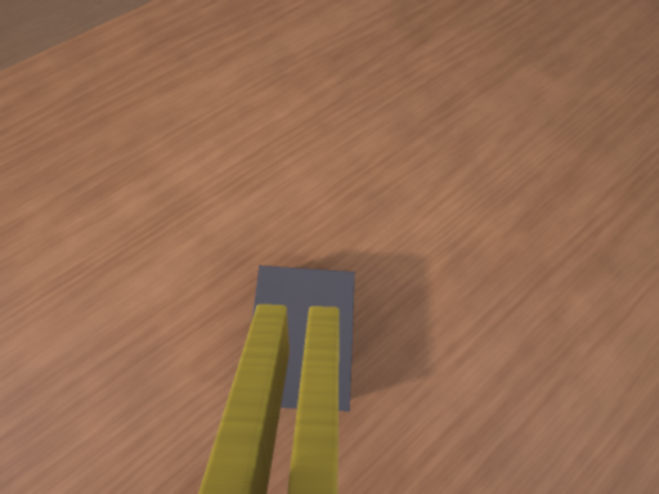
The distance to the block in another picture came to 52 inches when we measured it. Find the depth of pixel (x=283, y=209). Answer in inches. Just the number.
13.1
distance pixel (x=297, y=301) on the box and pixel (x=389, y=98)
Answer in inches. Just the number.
10.7
